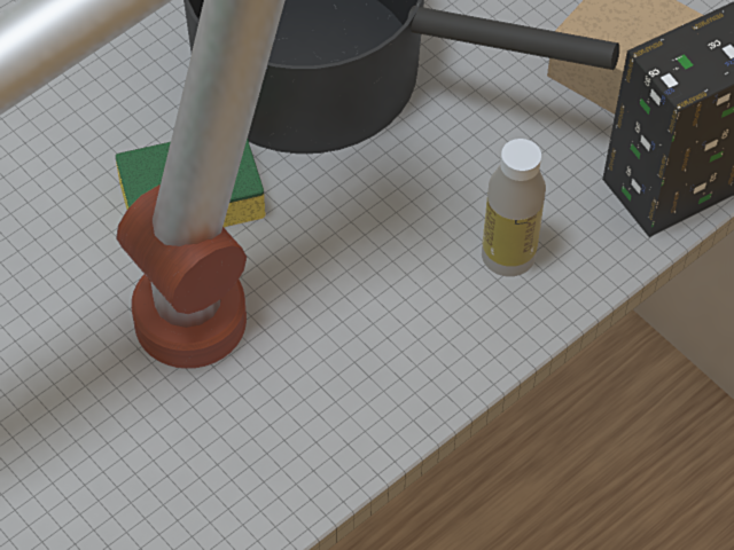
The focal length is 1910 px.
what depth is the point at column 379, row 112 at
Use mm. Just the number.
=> 1585
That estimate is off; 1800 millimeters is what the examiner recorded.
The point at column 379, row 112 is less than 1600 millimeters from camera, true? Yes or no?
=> No
